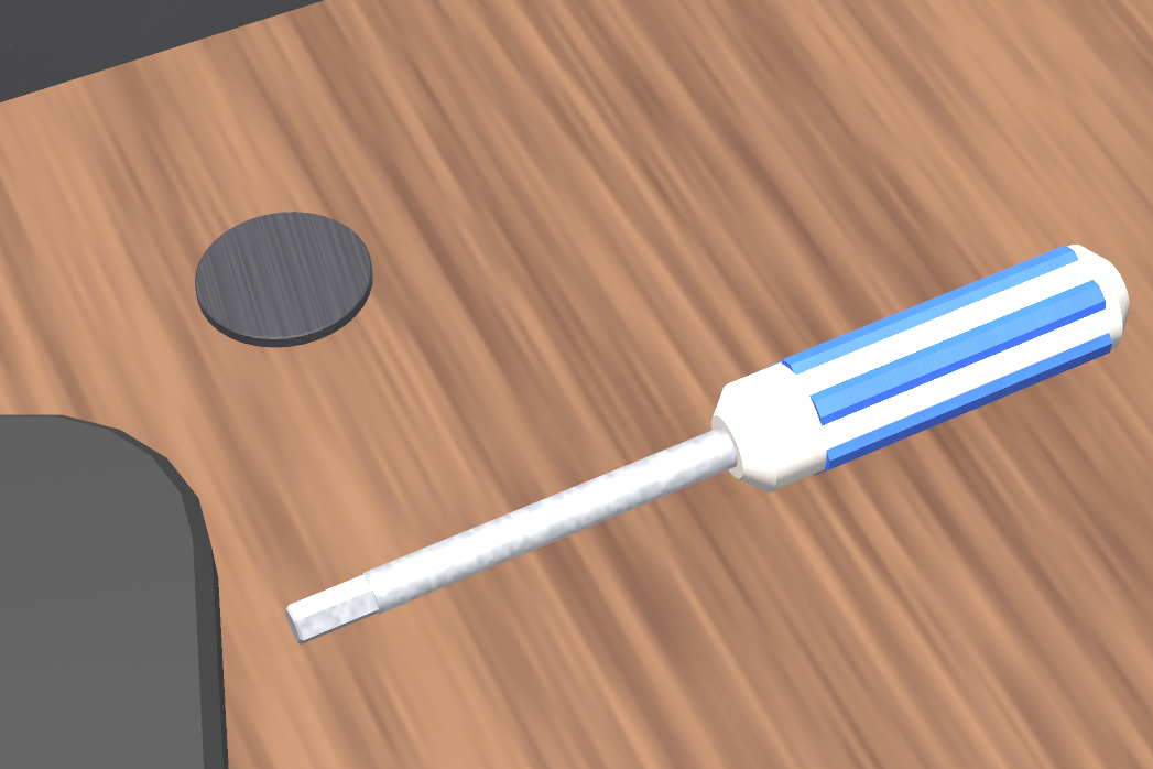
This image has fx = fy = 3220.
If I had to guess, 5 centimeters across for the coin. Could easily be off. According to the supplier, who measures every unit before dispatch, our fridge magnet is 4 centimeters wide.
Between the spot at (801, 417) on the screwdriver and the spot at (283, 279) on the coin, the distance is 8 centimeters.
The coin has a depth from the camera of 43 centimeters.
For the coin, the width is 2 centimeters.
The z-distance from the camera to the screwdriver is 39 centimeters.
